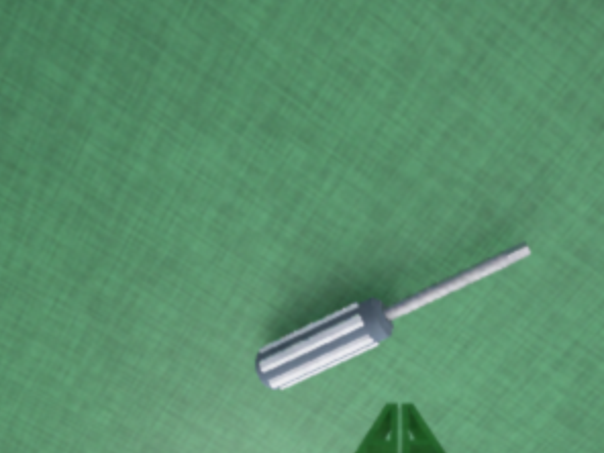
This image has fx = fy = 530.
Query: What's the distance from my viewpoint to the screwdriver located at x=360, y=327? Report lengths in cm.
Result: 24
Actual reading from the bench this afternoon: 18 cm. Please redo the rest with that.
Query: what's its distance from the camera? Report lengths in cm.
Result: 18
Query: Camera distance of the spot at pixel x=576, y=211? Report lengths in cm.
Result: 17.4
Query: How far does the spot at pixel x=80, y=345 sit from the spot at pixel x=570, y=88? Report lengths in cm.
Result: 20.3
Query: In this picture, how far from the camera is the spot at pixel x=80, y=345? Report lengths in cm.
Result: 21.7
